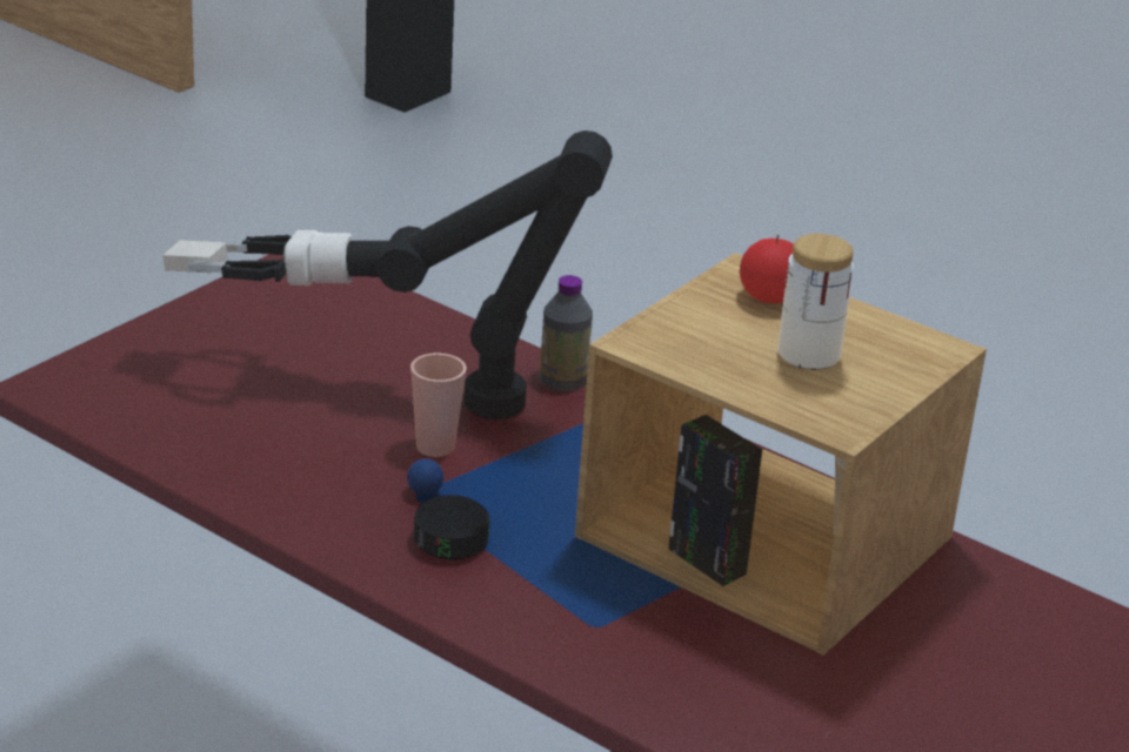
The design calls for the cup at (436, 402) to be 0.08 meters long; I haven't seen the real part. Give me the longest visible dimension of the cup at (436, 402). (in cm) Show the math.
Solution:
Depth: about 259.2 cm
Edges: (438, 354), (438, 456)
Apparent size = 456 - 354 = 102 px
Focal length: about 2170 px
True size = depth * apparent size / focal length = 259.2 * 102 / 2170 = 12.2 cm
